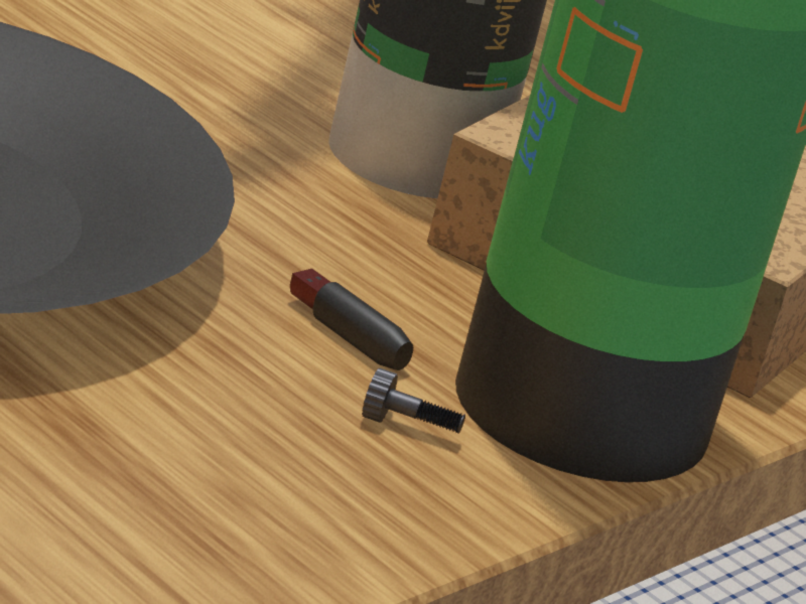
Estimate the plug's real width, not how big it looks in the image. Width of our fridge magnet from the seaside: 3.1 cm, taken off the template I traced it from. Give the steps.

Distance from the camera ≈ 74.3 cm
Opposite edges: (338, 335), (363, 301)
Span in pixels = √((363 − 338)² + (335 − 301)²) = 42 px
Focal length ≈ 2550 px
Physical span = distance from the camera × span in pixels / focal length = 74.3 × 42 / 2550 = 1.2 cm
